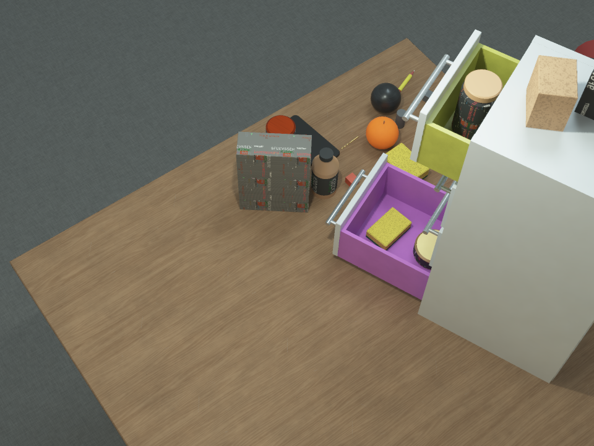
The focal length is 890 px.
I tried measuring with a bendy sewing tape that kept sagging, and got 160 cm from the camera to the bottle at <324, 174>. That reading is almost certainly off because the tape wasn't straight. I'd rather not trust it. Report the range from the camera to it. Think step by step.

Physical span ≈ 5.8 cm
Edges: (311, 172), (338, 174)
Span in pixels = √((338 - 311)² + (174 - 172)²) = 27 px
Distance = focal length · physical span / span in pixels = 890 · 5.8 / 27 = 191.2 cm
